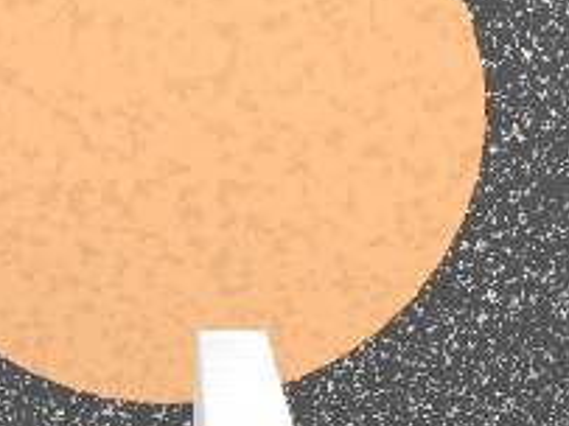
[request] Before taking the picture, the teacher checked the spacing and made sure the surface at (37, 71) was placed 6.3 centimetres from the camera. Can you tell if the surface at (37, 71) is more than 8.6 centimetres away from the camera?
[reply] no
